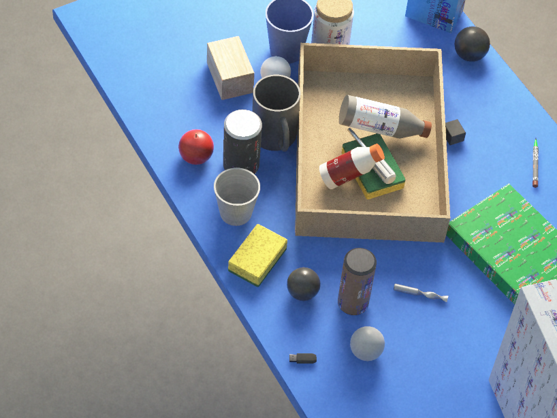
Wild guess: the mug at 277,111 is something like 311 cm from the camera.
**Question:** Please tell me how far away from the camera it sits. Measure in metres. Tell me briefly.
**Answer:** 2.55 m or so.

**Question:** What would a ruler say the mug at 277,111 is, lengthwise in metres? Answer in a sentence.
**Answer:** It comes to about 0.14 m.

